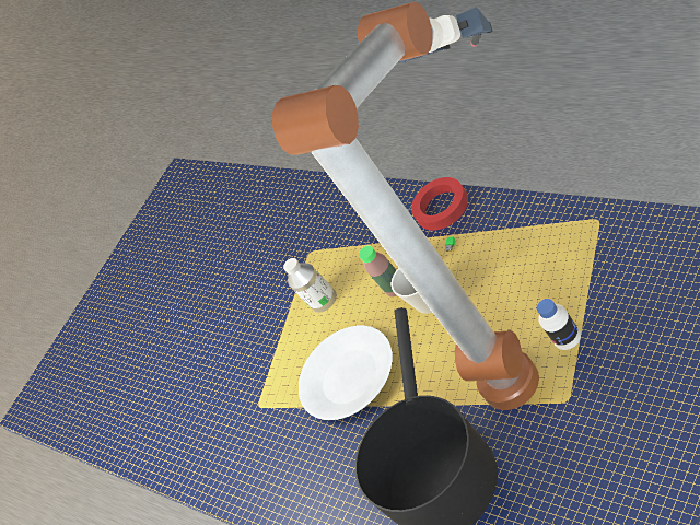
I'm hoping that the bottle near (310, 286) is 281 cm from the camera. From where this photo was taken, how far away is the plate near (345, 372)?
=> about 202 cm
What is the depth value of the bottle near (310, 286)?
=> about 209 cm
